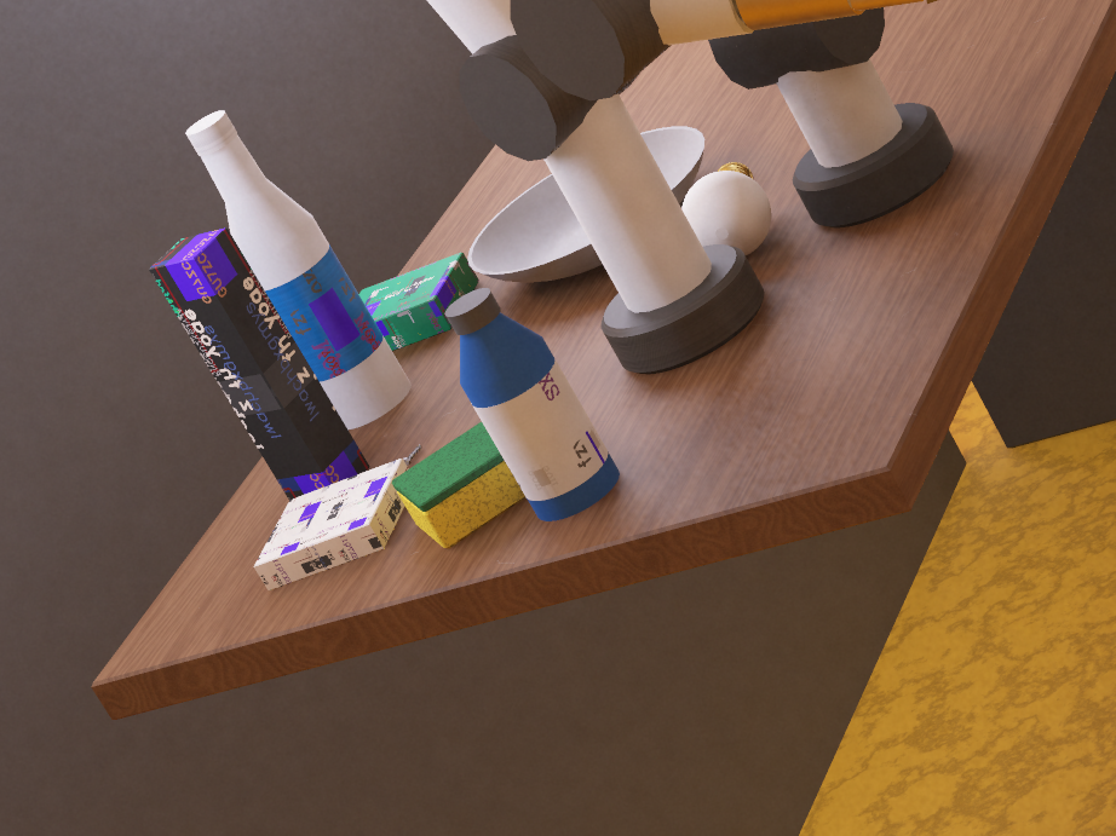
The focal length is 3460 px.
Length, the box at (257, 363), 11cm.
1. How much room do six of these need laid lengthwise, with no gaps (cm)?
66cm
